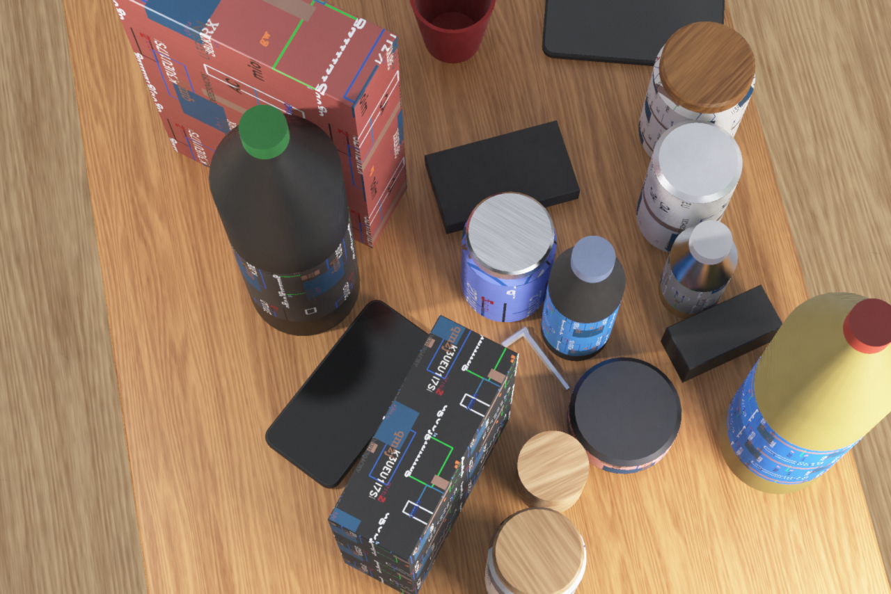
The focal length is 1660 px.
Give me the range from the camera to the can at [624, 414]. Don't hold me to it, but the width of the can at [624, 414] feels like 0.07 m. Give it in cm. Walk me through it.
Actual span ≈ 8.4 cm
Edges: (582, 445), (670, 381)
Span in the image = √((670 − 582)² + (445 − 381)²) = 109 px
Depth = focal length × actual span ÷ span in the image = 1660 × 8.4 ÷ 109 = 127.9 cm
